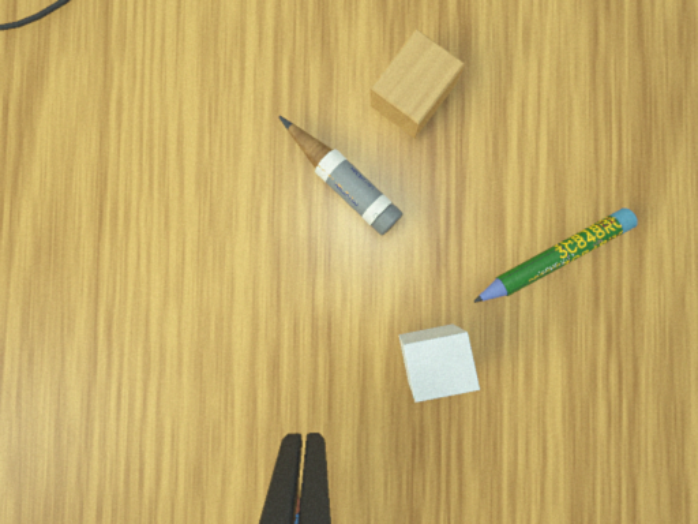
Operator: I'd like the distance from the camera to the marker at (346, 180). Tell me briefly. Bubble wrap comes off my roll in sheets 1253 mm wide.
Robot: The camera depth at the marker at (346, 180) is 259 mm.
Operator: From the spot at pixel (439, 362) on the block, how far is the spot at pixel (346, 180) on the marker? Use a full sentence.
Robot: Measured point to point, the spot at pixel (439, 362) on the block and the spot at pixel (346, 180) on the marker are 112 mm apart.
